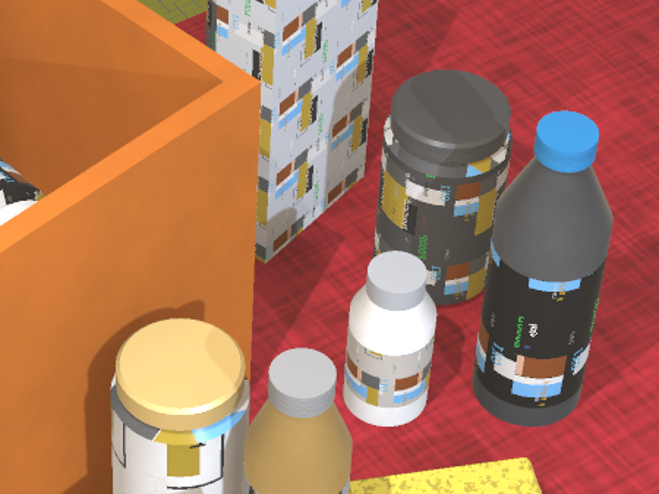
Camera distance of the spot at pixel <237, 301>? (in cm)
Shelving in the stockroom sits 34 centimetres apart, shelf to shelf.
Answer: It's about 114.1 centimetres away.
